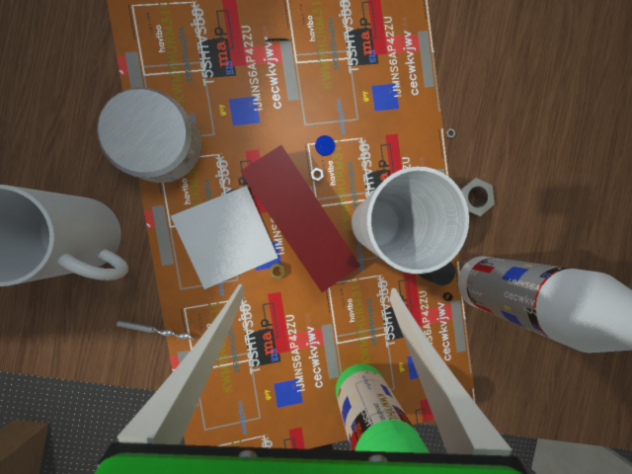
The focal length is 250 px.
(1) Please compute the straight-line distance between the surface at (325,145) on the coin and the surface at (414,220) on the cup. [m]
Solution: 0.129 m
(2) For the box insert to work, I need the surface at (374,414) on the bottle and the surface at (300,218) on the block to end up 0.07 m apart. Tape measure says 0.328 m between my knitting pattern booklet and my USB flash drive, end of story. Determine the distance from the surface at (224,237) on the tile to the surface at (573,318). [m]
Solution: 0.312 m
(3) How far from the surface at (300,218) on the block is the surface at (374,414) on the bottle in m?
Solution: 0.19 m
